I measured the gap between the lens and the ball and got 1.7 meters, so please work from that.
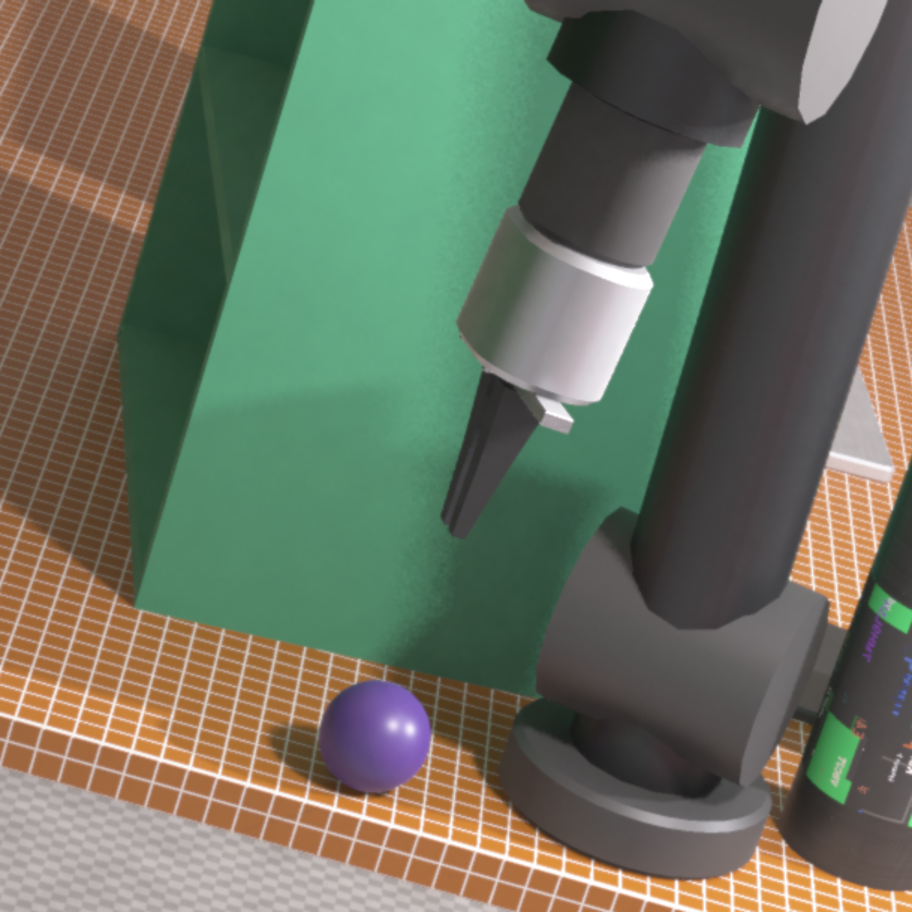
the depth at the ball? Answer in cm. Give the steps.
Distance from the camera = 170.0 cm (from the question)
Answer: 170.0 cm
